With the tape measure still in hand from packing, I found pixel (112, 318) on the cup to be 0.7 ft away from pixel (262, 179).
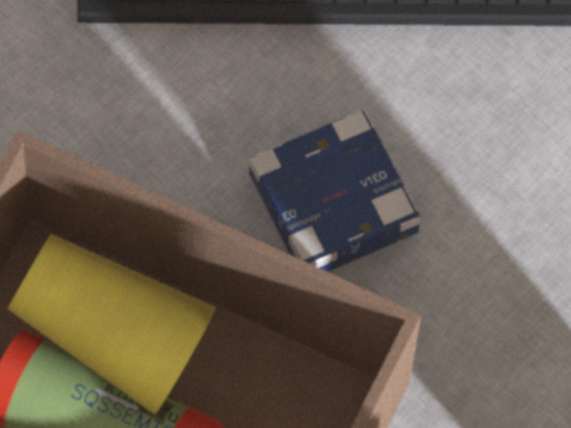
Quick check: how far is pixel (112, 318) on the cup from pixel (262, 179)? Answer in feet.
I get 0.7 ft.
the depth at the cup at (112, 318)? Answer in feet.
Depth: 8.6 ft.
